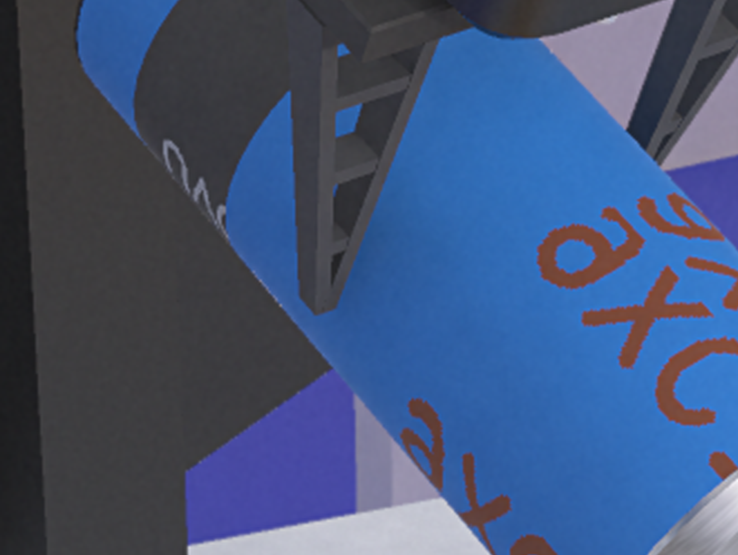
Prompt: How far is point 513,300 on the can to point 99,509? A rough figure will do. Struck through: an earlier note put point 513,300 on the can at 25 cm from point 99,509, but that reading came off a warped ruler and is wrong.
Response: 30 cm

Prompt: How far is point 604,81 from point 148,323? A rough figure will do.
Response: 307 cm

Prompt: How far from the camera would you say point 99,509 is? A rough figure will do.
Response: 75 cm

